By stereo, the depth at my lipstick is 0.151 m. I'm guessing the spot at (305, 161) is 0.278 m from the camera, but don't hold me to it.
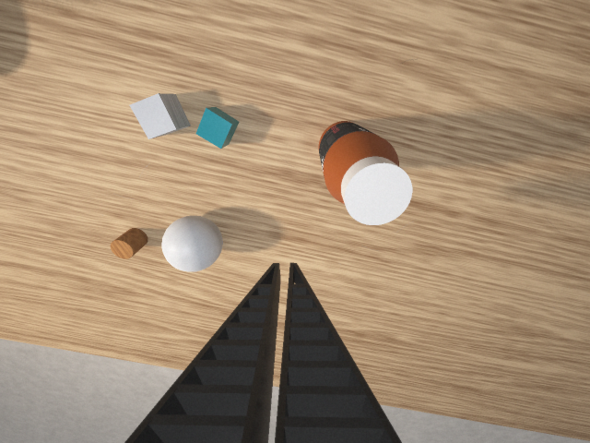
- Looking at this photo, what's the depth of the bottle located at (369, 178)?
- ~0.104 m.
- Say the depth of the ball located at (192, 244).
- ~0.214 m.
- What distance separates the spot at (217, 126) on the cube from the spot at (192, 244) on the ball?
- ~0.104 m.
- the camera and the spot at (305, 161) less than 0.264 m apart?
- Yes.
